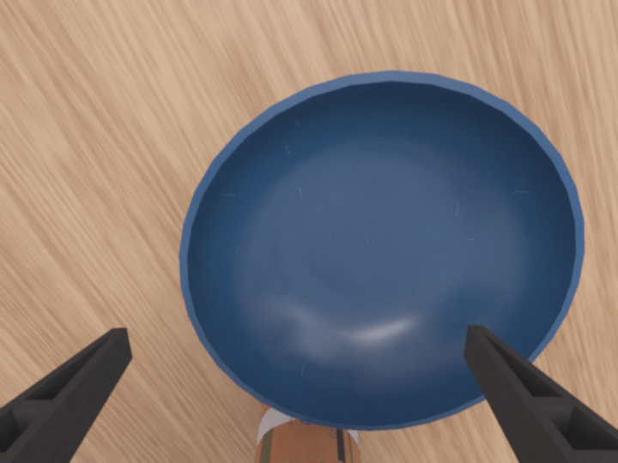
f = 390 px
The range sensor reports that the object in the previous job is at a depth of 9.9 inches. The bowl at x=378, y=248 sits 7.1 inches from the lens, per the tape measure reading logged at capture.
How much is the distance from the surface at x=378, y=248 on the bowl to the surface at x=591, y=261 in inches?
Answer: About 4.1 inches.
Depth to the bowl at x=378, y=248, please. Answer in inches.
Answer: 7.1 inches.
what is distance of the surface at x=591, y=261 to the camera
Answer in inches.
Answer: About 7.3 inches.
